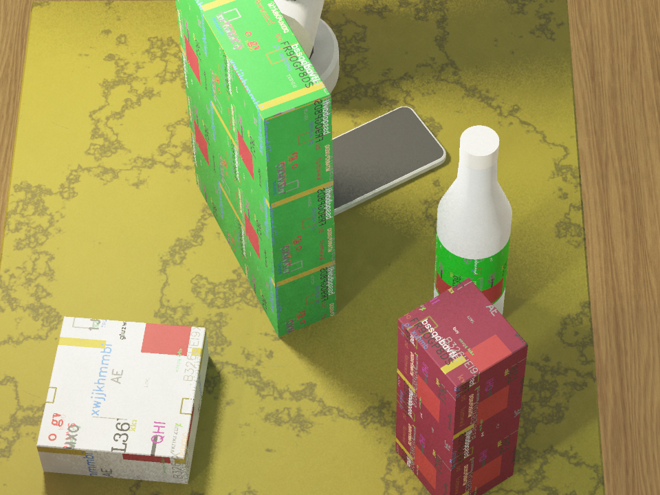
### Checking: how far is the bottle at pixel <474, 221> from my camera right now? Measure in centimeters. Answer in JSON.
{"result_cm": 163}

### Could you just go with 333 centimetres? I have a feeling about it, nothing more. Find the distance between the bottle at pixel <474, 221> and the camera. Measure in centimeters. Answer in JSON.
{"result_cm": 163}

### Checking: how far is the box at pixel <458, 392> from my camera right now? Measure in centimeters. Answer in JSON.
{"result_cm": 150}

